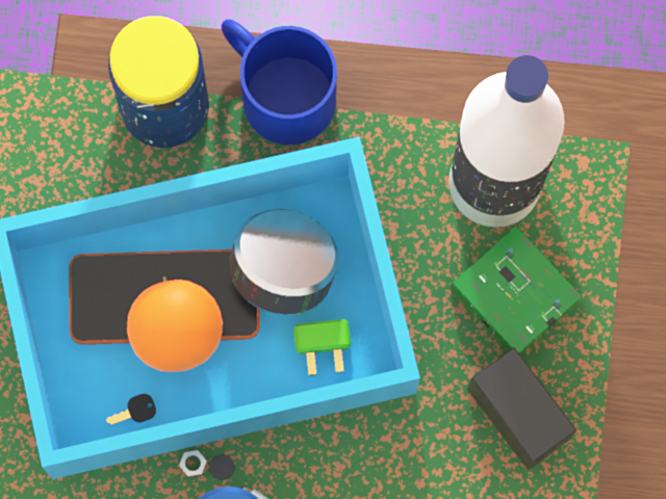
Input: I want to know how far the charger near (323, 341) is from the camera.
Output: Roughly 1.9 meters.
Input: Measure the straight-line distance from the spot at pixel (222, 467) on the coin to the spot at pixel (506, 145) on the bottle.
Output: Roughly 0.37 meters.
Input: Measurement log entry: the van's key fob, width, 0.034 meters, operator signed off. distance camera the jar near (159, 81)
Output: Roughly 1.82 meters.
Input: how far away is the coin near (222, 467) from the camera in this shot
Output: Roughly 1.89 meters.
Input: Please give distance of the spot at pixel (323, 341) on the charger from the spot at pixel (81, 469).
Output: Roughly 0.22 meters.
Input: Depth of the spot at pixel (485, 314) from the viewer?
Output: Roughly 1.89 meters.
